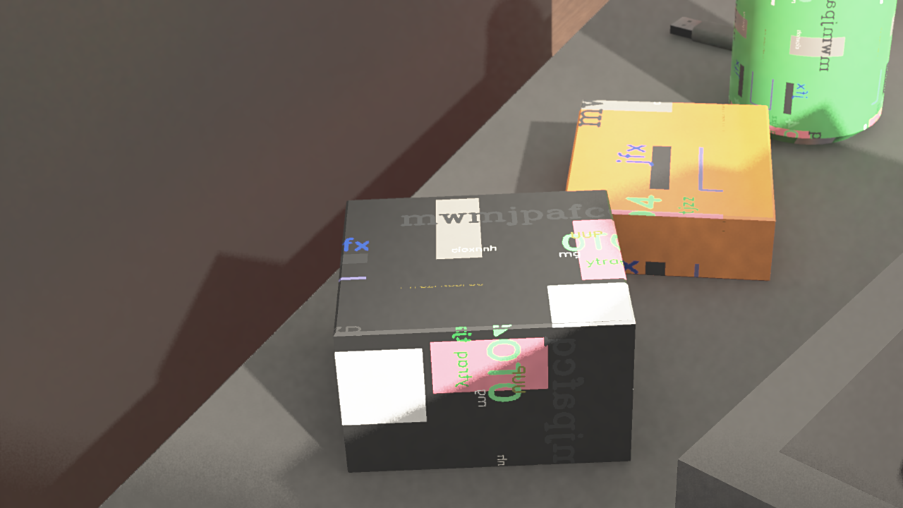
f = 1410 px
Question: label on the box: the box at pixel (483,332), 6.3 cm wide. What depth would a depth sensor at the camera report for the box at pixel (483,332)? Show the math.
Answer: Real size ≈ 6.3 cm (your figure)
Edges: (333, 336), (634, 324)
Size in the image = √((634 - 333)² + (336 - 324)²) = 301 px
Depth = focal length · real size / size in the image = 1410 · 6.3 / 301 = 29.5 cm
